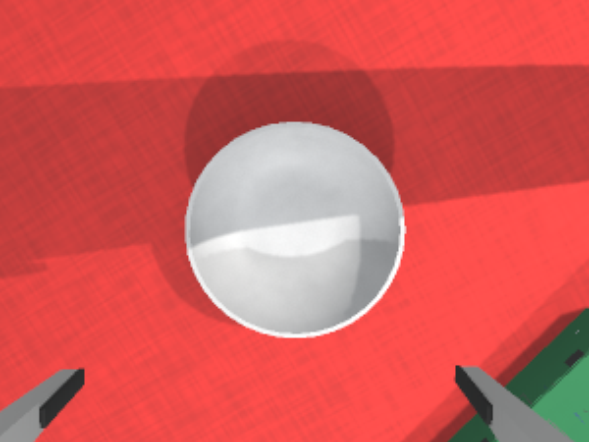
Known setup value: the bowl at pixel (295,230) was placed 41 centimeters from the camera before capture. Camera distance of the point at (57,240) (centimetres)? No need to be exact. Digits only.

42

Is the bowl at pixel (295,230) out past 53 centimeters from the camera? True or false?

false

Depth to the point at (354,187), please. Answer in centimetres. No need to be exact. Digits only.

40

